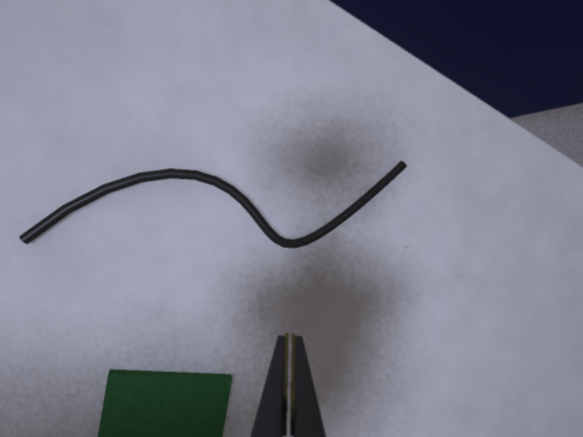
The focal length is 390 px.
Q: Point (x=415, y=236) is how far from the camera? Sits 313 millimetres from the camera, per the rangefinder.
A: 313 millimetres
